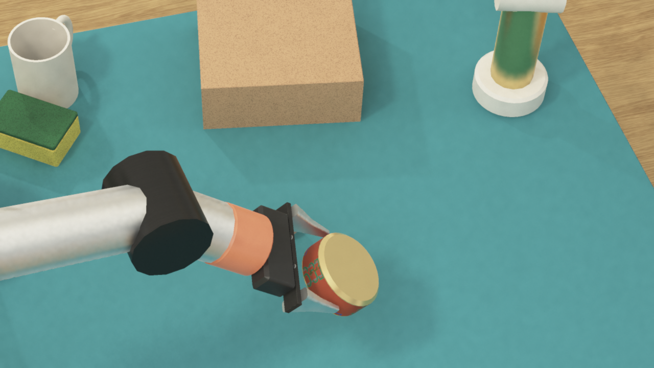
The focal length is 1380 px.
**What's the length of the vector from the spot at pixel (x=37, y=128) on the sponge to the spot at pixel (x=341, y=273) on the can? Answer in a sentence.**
A string stretched from the spot at pixel (x=37, y=128) on the sponge to the spot at pixel (x=341, y=273) on the can would measure 47.6 centimeters.

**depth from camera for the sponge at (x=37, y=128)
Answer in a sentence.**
Relative to the camera, the sponge at (x=37, y=128) sits at a depth of 168.3 centimeters.

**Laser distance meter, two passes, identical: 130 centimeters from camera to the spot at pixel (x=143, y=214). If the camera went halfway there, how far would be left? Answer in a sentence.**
That comes to 65 centimeters.

